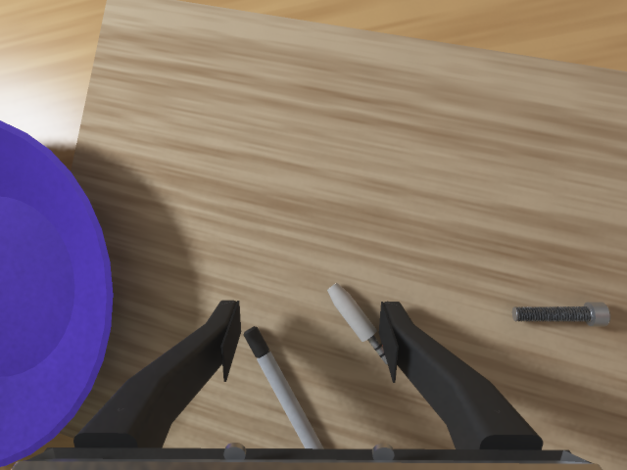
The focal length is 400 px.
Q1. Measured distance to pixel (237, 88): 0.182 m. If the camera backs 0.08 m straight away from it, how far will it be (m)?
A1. 0.262 m.

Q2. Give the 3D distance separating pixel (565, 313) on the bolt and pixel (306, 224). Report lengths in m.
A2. 0.11 m.

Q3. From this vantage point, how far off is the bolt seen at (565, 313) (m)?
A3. 0.154 m.

